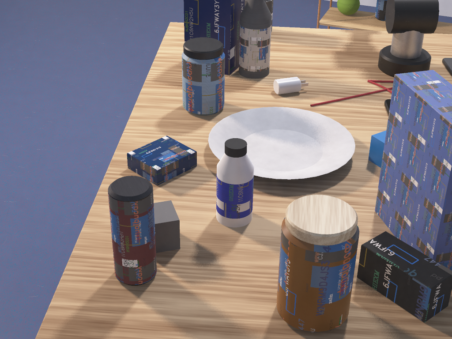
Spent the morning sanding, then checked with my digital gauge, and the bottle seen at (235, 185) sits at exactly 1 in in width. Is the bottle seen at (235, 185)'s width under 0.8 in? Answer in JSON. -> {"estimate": false}
